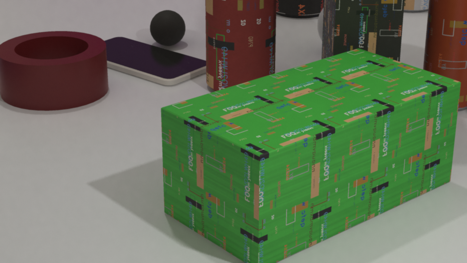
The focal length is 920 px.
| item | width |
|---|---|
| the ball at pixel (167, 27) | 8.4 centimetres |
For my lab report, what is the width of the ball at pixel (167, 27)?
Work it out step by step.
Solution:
Real size = 8.4 cm, as given
There's nothing to calculate: the width is 8.4 cm.
